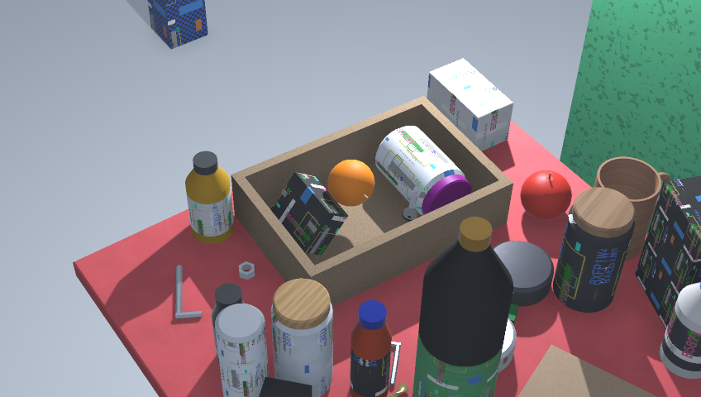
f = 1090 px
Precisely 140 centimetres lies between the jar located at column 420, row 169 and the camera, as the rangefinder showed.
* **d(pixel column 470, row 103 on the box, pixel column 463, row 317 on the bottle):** 52.9 centimetres
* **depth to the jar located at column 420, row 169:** 140 centimetres
